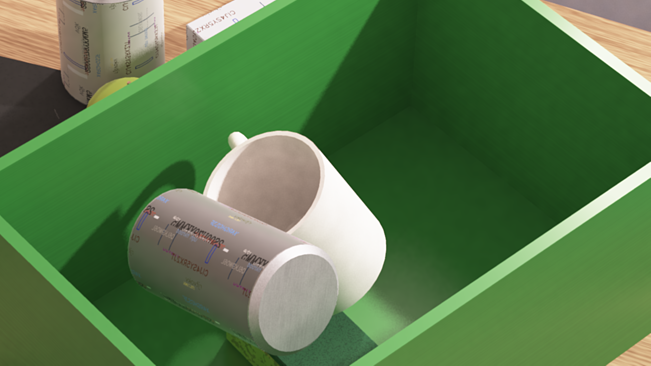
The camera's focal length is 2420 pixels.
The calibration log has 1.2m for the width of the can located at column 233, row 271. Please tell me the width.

I think there's been a mix-up: it looks like 0.06m, not 1.2m.

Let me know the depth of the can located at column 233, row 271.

About 1.36m.

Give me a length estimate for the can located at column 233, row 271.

About 0.13m.

